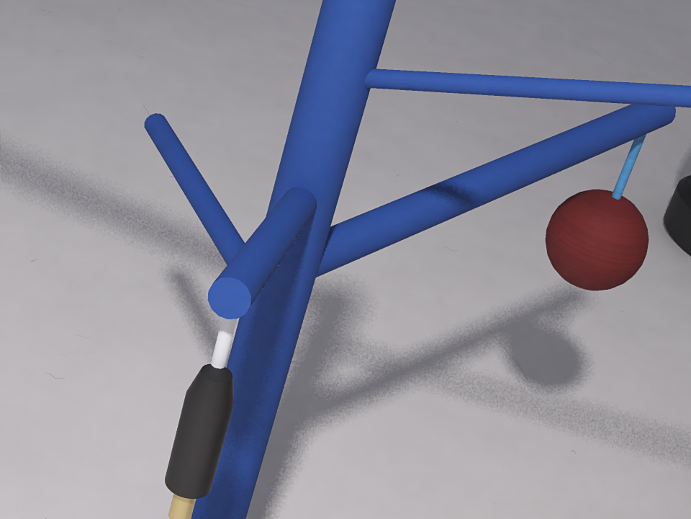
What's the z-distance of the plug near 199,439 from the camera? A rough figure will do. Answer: 11 inches
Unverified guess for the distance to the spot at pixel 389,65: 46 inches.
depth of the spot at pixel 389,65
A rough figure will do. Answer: 44 inches
